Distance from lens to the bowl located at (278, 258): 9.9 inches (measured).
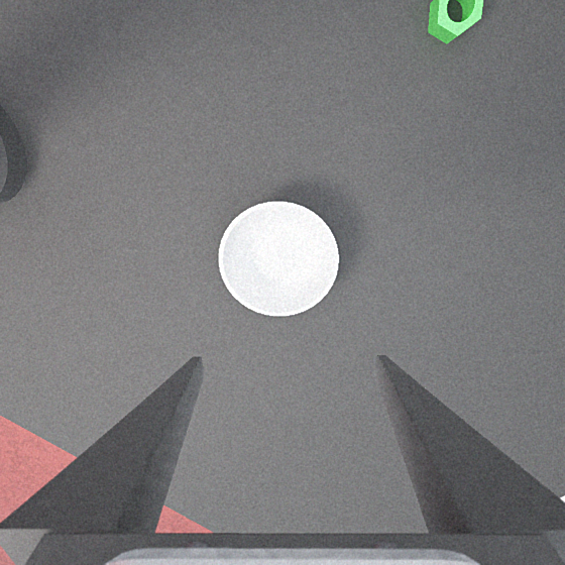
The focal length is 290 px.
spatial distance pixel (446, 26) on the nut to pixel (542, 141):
4.4 inches.
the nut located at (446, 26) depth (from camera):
7.2 inches.
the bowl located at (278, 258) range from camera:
9.9 inches.
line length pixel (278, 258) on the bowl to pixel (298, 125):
4 inches.
